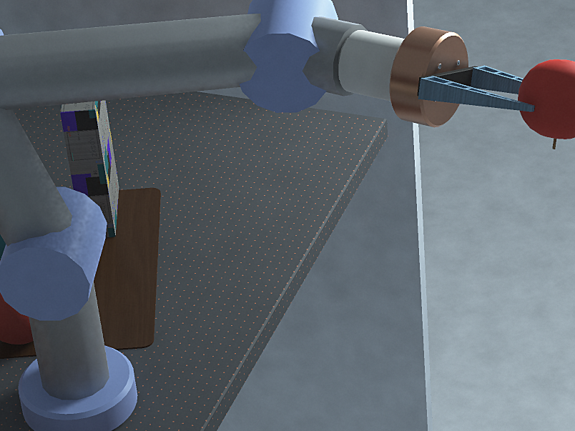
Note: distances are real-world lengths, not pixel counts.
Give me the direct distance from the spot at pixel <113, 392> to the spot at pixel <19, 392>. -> Between the spot at pixel <113, 392> and the spot at pixel <19, 392>, the distance is 0.09 meters.
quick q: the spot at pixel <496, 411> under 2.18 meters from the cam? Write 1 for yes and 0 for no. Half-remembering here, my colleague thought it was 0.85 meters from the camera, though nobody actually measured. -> 0
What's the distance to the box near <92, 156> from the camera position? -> The distance between the lens and the box near <92, 156> is 2.12 meters.
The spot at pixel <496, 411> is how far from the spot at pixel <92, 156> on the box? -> From the spot at pixel <92, 156> on the box to the spot at pixel <496, 411> it is 1.14 meters.
